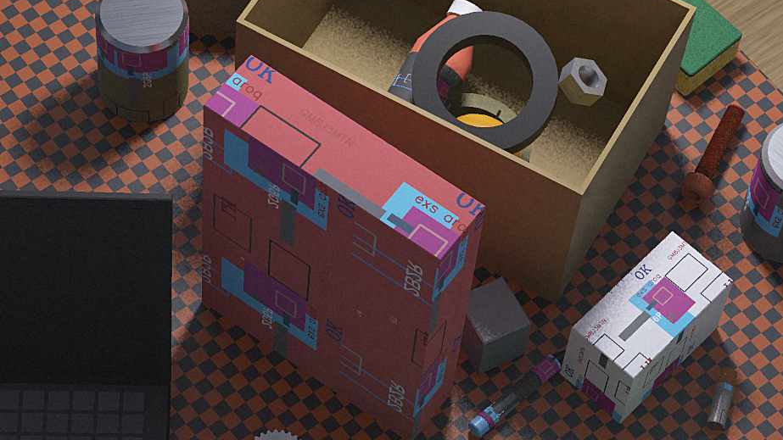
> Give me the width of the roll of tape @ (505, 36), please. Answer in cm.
11 centimeters
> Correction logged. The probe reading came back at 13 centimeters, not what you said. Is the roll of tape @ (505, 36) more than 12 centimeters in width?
Yes
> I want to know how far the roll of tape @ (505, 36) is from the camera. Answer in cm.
238 centimeters
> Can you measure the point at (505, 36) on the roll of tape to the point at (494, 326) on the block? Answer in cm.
26 centimeters
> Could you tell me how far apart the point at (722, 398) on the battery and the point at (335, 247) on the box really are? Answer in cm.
42 centimeters
